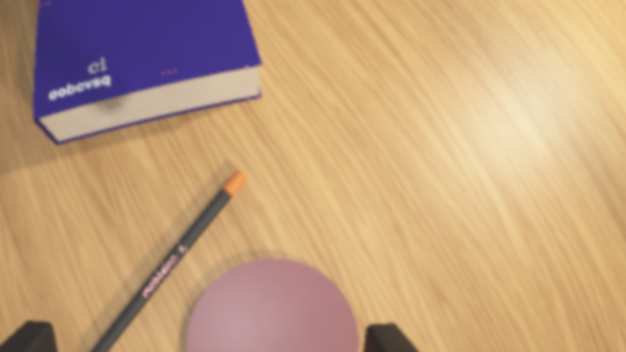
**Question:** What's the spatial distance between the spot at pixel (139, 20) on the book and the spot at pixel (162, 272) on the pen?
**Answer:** 0.143m

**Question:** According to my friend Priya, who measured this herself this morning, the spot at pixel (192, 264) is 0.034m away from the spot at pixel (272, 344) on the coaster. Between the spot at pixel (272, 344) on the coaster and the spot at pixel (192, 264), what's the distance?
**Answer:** 0.034m

